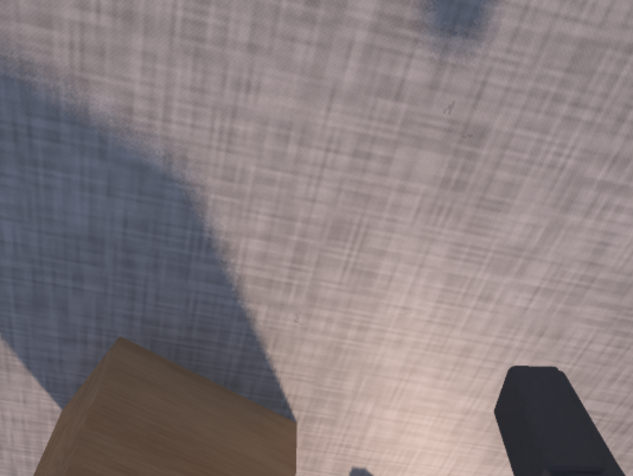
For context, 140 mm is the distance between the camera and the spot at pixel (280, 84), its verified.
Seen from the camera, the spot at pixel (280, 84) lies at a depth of 140 mm.
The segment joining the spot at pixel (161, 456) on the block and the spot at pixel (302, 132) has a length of 103 mm.
